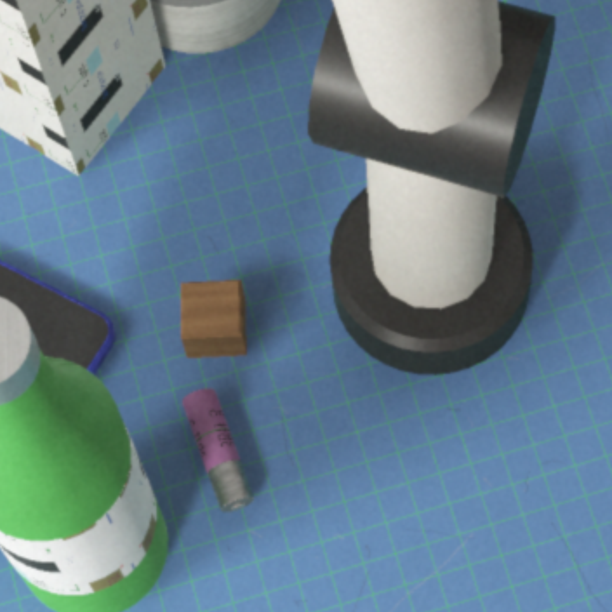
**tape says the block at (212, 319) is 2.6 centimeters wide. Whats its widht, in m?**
0.026 m

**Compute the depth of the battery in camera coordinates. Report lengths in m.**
0.83 m

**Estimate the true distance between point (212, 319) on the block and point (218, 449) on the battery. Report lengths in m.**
0.053 m

